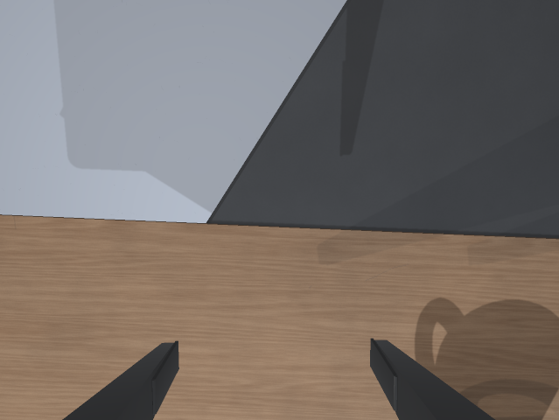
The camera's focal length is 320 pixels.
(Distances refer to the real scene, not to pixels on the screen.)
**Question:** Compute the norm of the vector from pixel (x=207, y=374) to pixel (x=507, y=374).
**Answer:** Roughly 7.4 in

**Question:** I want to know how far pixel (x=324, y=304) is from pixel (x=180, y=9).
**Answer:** Roughly 34.7 in

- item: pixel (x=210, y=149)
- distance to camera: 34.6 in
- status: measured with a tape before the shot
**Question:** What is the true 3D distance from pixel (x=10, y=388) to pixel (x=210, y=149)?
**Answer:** Roughly 28.8 in

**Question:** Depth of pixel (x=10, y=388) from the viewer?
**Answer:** Roughly 8 in

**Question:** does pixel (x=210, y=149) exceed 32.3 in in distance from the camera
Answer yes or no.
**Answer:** Yes

